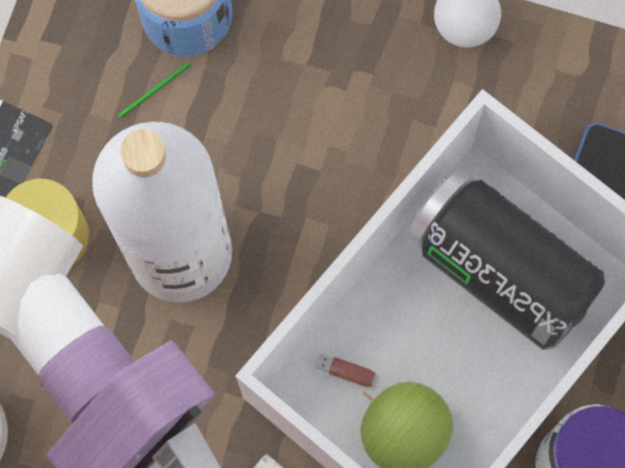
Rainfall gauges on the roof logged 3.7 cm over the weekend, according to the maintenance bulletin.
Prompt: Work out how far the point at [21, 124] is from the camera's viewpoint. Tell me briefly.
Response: Looks like 153.8 cm.

